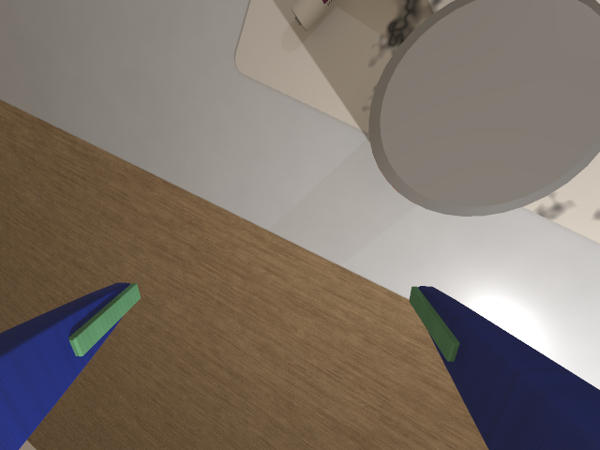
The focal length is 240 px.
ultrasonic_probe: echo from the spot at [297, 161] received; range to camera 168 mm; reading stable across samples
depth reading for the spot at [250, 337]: 912 mm
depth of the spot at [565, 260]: 129 mm
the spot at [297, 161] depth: 168 mm
